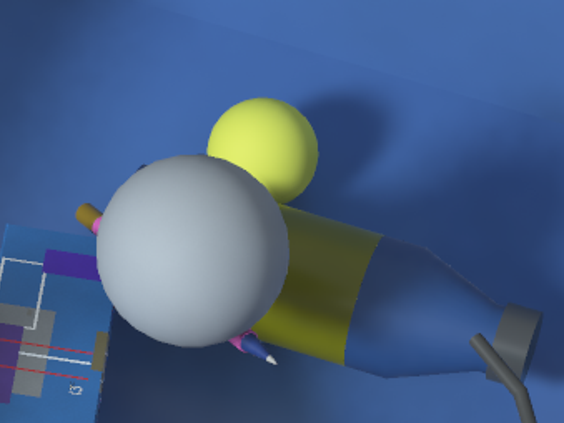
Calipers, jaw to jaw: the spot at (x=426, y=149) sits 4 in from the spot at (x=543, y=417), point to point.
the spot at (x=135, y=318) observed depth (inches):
34.7
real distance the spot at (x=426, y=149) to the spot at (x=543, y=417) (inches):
4
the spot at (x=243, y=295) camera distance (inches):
34.4
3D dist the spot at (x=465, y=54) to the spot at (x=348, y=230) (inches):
3.6
